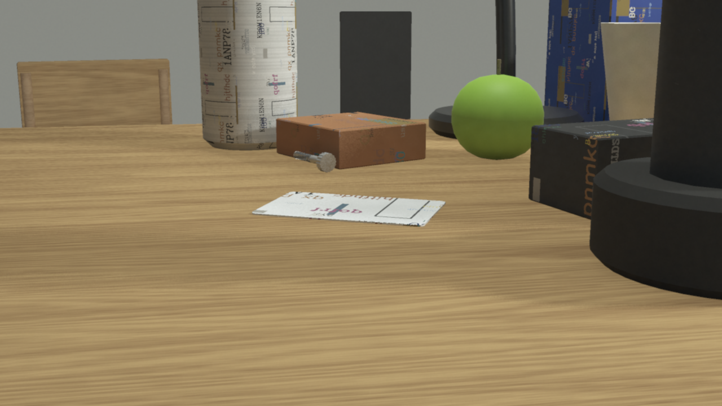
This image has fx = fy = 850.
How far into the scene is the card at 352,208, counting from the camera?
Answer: 42 centimetres
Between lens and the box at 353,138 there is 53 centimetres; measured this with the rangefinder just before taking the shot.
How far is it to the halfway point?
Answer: 26.5 centimetres
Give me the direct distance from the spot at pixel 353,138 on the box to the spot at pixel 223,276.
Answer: 23.2 centimetres
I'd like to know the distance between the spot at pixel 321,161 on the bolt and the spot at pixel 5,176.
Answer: 18.9 centimetres
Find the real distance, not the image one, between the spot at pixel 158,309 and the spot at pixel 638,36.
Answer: 44 centimetres
